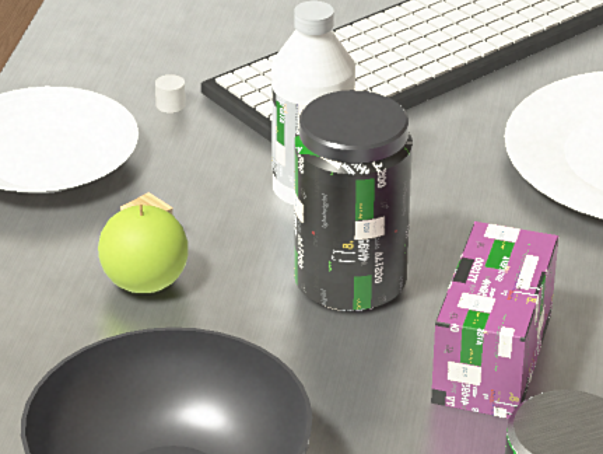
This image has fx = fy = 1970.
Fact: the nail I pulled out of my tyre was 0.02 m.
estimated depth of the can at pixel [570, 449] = 1.28 m
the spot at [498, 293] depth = 1.35 m
